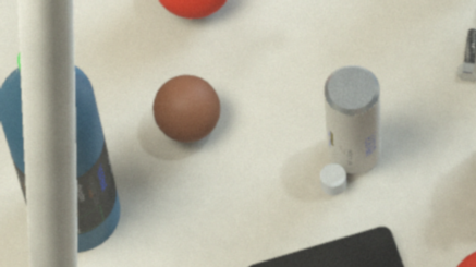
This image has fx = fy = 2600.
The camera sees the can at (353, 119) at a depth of 244 centimetres.
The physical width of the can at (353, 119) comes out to 5 centimetres.
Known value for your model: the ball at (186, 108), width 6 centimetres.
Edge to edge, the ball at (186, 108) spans 6 centimetres.
